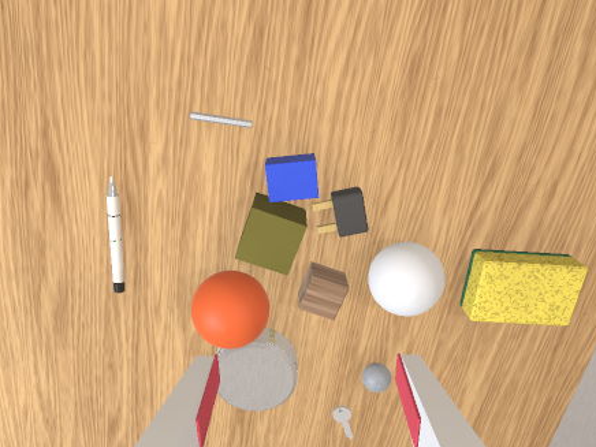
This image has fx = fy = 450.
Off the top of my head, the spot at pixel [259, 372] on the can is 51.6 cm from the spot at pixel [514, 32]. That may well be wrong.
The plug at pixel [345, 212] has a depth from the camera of 39.5 cm.
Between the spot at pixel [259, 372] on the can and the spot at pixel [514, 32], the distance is 37 cm.
